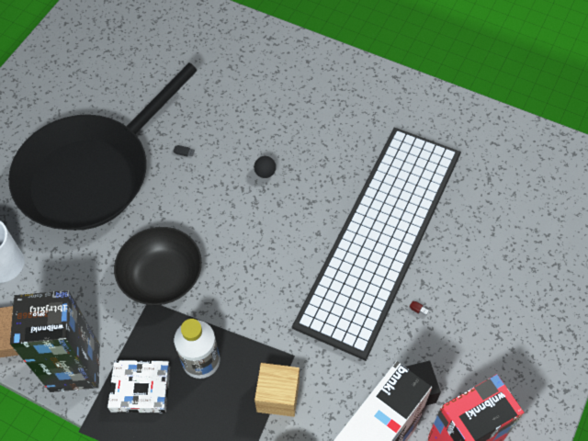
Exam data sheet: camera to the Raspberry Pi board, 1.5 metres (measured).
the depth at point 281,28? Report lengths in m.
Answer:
1.69 metres
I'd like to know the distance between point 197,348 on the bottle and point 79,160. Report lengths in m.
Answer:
0.48 metres
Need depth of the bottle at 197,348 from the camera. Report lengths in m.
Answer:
1.24 metres
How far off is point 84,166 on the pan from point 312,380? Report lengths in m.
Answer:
0.57 metres
